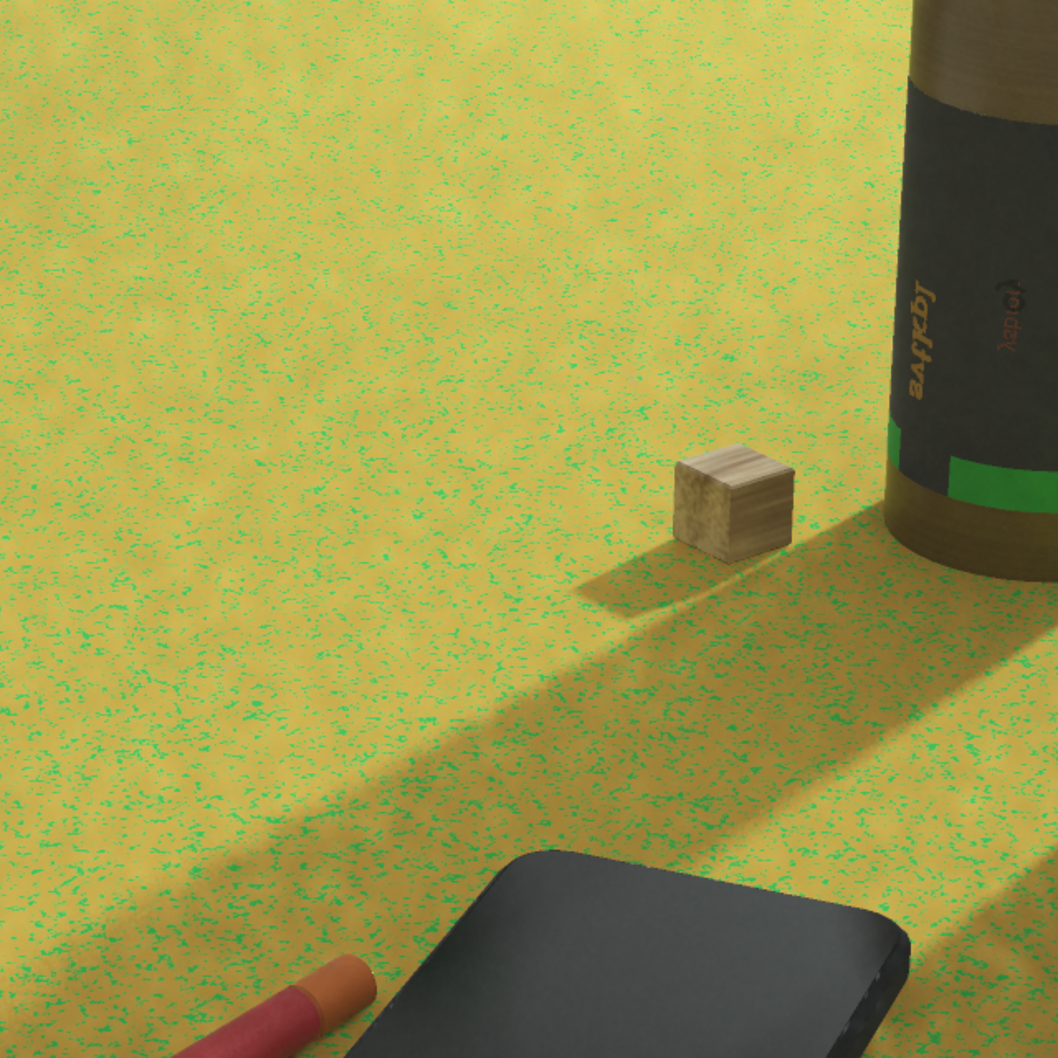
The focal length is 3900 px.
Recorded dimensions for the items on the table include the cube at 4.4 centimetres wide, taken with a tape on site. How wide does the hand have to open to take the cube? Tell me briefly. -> The width of the cube is 4.4 centimetres.
